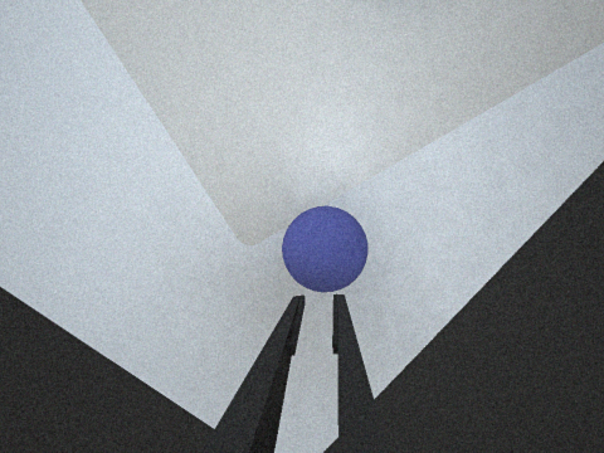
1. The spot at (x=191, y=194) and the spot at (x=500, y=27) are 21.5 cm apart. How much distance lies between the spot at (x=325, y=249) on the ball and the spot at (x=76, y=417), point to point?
111.2 cm.
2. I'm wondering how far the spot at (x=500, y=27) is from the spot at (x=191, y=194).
21.5 cm.
